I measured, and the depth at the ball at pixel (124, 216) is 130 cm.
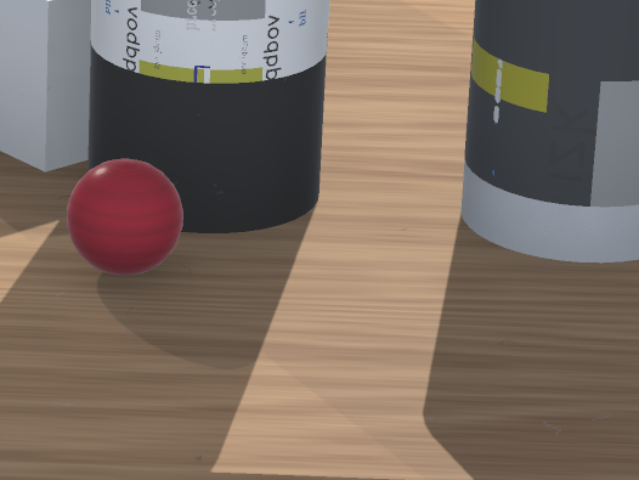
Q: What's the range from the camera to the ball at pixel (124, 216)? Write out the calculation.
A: Distance from the camera ~ 130.0 cm (from the question)
There's nothing to calculate: the depth is 130.0 cm.
